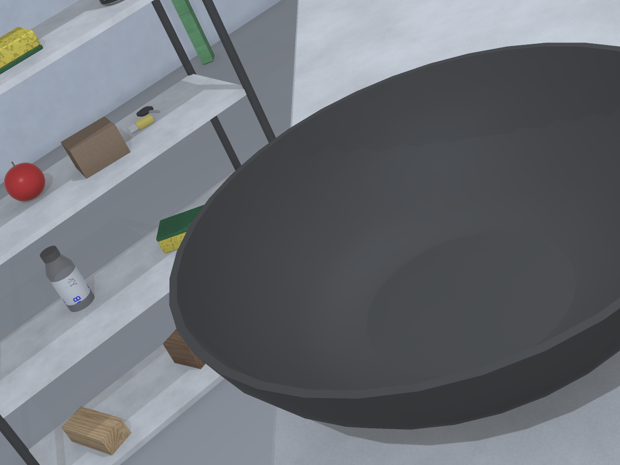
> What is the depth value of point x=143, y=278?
Maybe 61.5 inches.
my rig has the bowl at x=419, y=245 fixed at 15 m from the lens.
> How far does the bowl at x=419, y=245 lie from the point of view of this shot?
About 15.1 inches, going by the photo. Is 15 m a typo?
